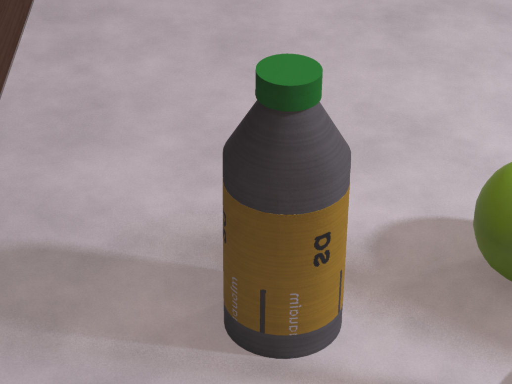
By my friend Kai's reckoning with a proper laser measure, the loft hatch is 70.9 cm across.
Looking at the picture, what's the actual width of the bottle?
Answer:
5.9 cm.
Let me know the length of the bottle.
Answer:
15.1 cm.
